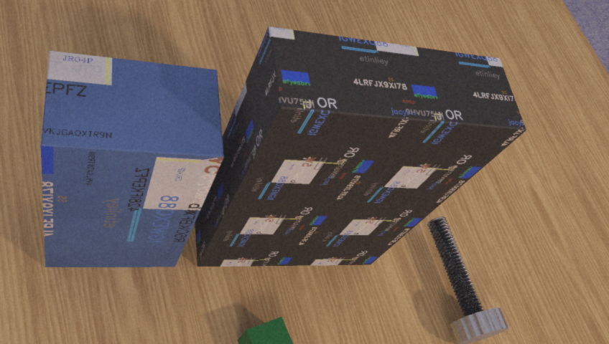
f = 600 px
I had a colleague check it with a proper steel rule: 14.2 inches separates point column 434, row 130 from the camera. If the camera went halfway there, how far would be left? 7.1 inches
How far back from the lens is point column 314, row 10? 28.1 inches
